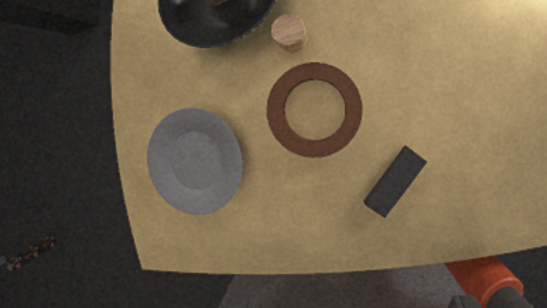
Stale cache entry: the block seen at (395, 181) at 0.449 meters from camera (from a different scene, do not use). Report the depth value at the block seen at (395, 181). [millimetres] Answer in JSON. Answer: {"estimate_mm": 357}
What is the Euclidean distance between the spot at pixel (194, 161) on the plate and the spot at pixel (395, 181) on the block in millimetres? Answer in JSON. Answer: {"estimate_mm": 267}
